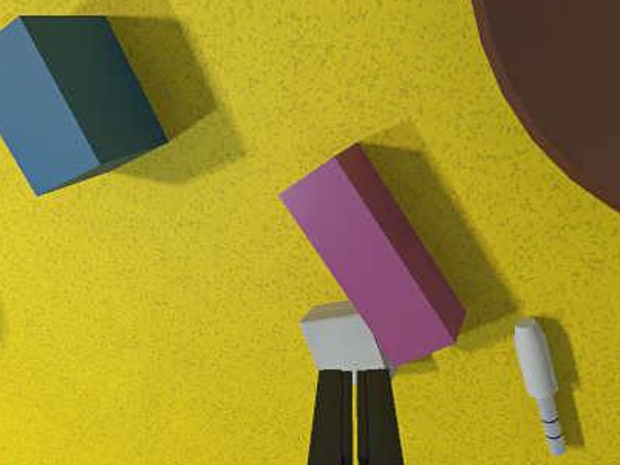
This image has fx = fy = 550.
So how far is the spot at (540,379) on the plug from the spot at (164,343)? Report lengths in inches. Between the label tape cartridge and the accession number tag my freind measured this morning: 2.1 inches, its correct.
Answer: about 7.2 inches
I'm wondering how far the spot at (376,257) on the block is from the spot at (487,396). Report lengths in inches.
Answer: about 3.2 inches
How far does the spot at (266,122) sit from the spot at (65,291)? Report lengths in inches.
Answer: about 6.2 inches
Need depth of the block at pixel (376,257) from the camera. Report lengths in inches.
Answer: about 7.4 inches
